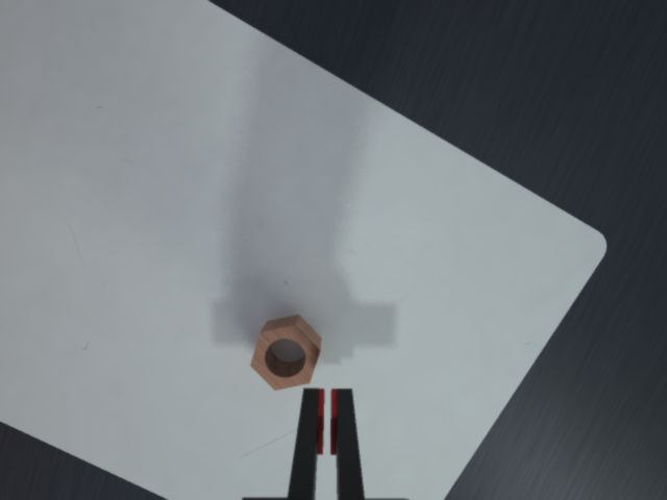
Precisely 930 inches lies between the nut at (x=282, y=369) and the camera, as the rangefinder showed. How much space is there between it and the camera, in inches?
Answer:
About 6.7 inches, going by the photo. Is 930 inches a typo?
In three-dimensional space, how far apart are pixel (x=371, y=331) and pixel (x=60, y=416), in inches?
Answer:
The distance is about 7.3 inches.
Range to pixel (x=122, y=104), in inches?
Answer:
Estimated at 6.4 inches.
